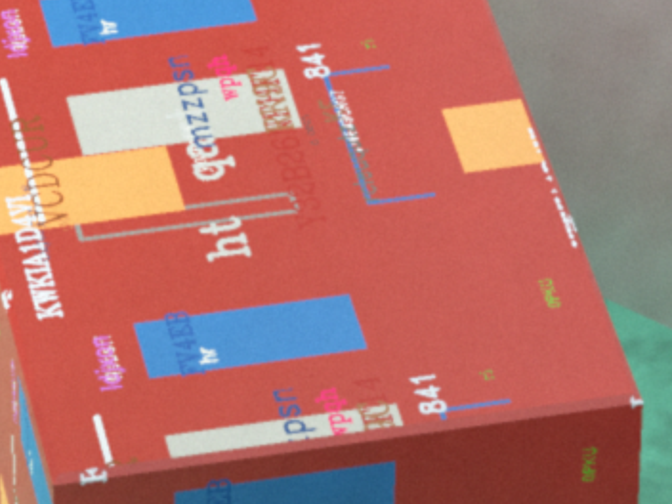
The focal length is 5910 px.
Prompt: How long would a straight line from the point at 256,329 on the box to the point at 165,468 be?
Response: 2.3cm

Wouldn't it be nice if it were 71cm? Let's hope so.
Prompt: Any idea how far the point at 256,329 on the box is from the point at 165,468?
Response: 2.3cm

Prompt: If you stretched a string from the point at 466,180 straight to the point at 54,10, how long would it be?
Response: 5.5cm

